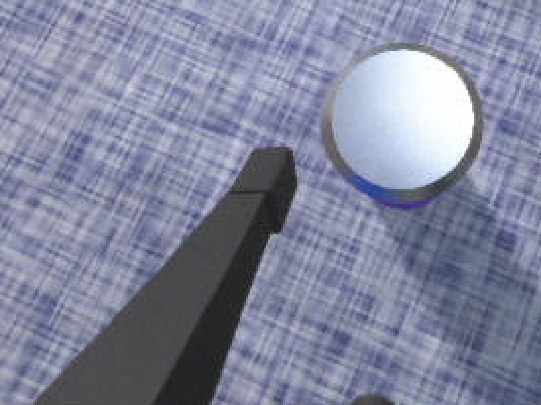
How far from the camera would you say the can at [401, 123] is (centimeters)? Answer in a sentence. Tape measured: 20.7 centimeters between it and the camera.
The z-distance from the camera to the can at [401, 123] is 20.7 centimeters.
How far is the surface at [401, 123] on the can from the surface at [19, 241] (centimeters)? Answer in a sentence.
Taking depth into account, the surface at [401, 123] on the can and the surface at [19, 241] are 31.7 centimeters apart.
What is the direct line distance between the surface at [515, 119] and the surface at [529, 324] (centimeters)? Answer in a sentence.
The direct distance between the surface at [515, 119] and the surface at [529, 324] works out to 14.1 centimeters.
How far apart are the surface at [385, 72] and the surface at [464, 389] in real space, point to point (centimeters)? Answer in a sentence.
In the real scene, the surface at [385, 72] and the surface at [464, 389] are separated by 24.4 centimeters, point to point.
